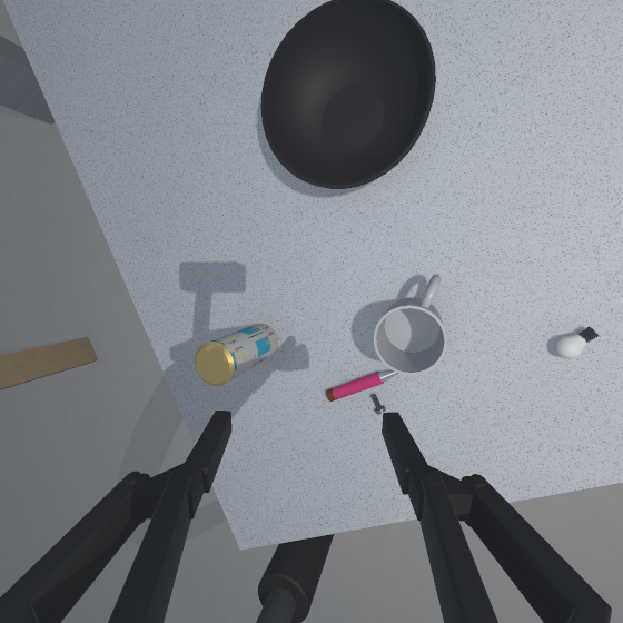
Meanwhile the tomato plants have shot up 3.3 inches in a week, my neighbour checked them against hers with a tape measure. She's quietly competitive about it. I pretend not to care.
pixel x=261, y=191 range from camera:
19.2 inches.
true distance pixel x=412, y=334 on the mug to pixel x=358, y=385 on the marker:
3.9 inches.
